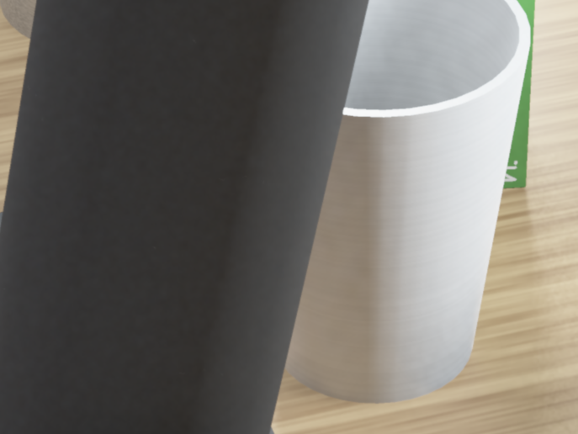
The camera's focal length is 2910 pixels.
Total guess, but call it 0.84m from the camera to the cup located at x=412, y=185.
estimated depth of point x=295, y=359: 0.87m.
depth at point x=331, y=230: 0.83m.
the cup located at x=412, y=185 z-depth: 0.81m.
